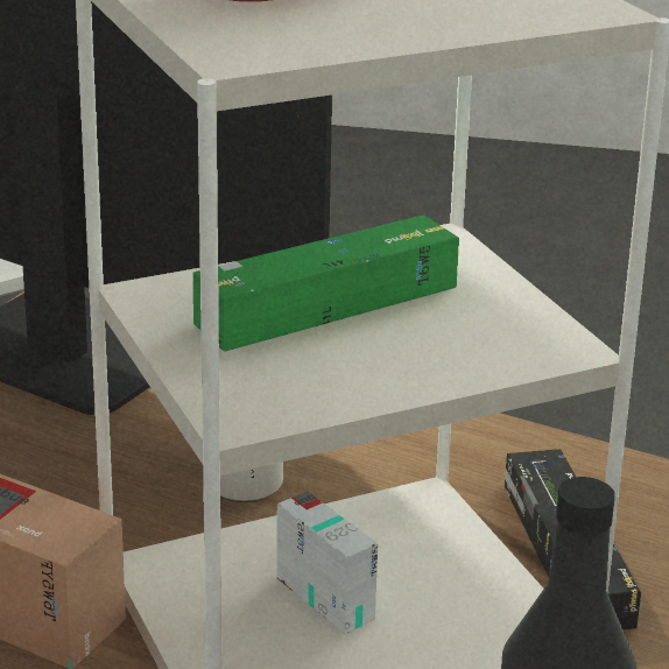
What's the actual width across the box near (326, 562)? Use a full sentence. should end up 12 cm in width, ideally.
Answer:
The span of the box near (326, 562) from edge to edge is 9 cm.
